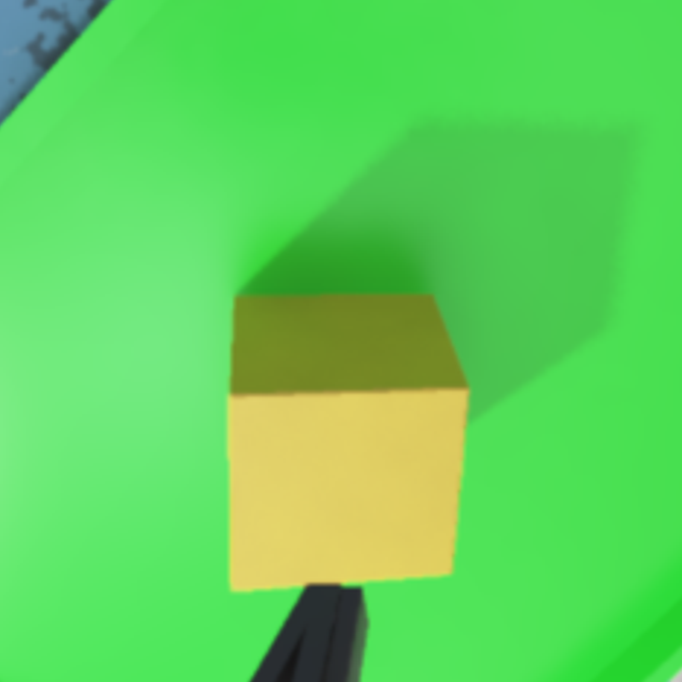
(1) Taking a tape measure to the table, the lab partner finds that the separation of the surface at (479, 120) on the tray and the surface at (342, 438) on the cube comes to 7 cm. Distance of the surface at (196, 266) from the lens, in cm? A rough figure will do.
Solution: 21 cm.
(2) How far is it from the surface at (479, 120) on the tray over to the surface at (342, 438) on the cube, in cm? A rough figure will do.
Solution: That's given as 7 cm.
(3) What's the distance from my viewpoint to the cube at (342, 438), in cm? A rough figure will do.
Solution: It's 18 cm away.
